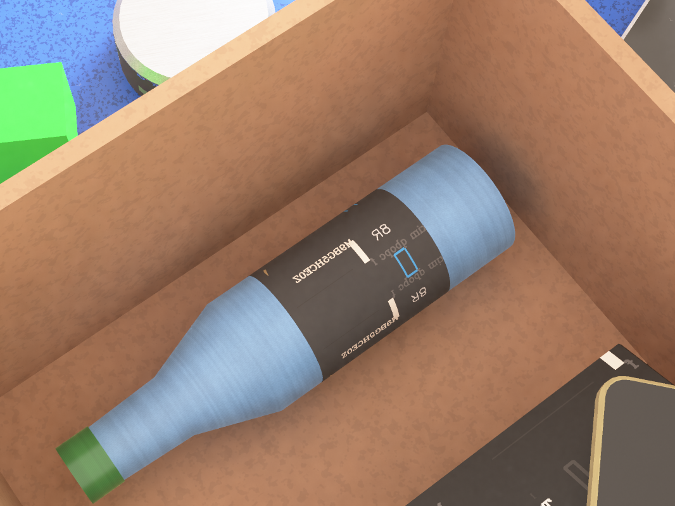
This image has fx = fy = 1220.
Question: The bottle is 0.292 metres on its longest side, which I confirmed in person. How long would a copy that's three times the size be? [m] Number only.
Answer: 0.876

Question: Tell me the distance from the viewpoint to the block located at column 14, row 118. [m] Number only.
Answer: 0.7

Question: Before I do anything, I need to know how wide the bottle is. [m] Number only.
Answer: 0.074

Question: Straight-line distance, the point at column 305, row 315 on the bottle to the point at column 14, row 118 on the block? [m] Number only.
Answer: 0.202

